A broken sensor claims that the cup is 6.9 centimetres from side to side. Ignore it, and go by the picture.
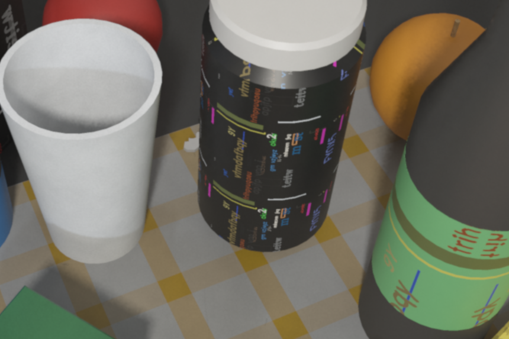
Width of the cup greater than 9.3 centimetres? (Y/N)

N

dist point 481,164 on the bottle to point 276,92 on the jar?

Straight-line distance, point 481,164 on the bottle to point 276,92 on the jar: 8.6 centimetres.

